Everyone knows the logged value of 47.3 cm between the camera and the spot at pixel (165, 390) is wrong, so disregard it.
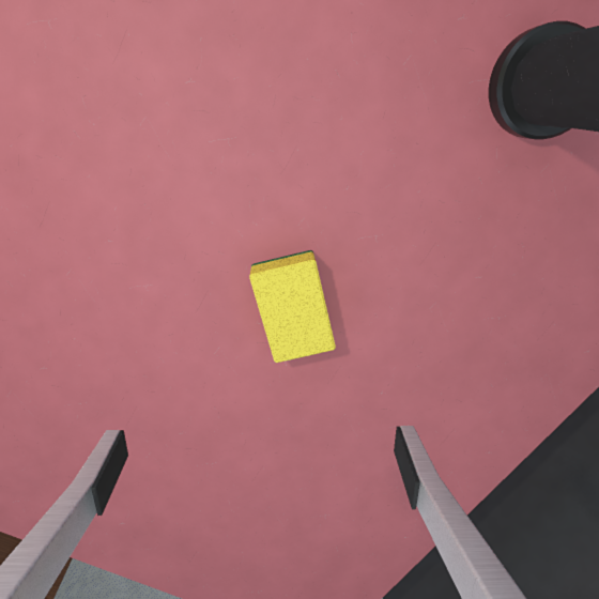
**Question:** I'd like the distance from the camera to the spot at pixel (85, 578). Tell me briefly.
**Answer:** Looks like 191.8 cm.

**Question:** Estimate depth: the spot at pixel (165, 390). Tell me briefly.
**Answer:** About 49.9 cm from the camera.

